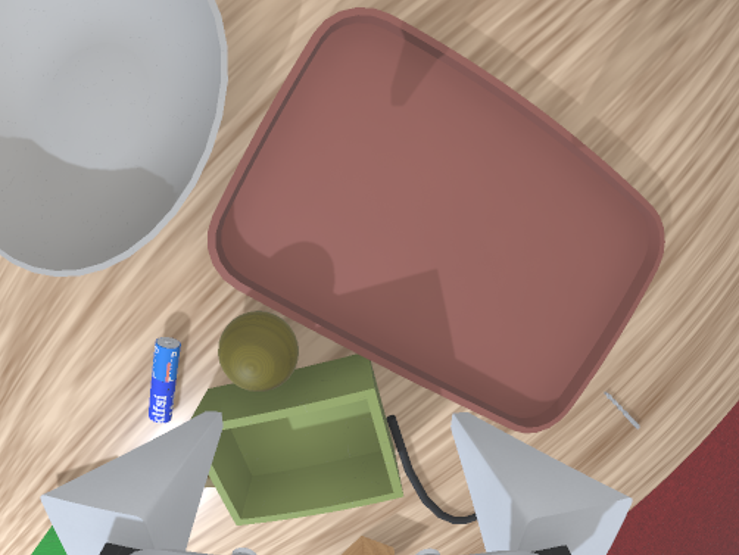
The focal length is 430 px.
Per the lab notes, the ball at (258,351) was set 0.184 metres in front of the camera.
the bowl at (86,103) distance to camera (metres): 0.181
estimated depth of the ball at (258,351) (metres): 0.184
